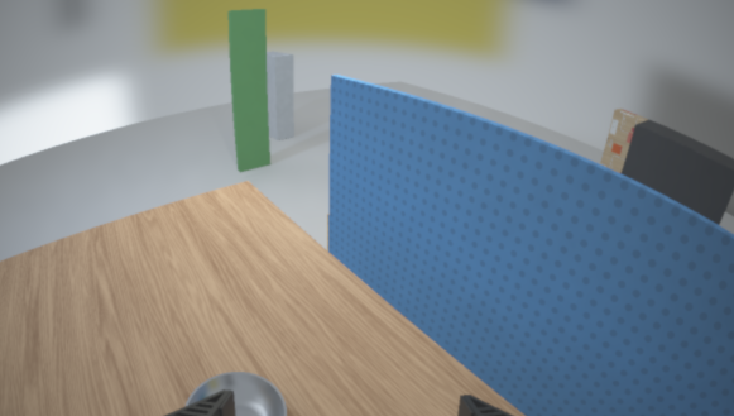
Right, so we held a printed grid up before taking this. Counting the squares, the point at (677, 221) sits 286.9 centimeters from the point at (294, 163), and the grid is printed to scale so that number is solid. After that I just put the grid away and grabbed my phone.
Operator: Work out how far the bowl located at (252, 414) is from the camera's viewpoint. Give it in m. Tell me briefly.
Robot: It's 0.413 meters away.
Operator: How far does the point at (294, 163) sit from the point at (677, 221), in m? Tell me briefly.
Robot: I get 2.869 meters.
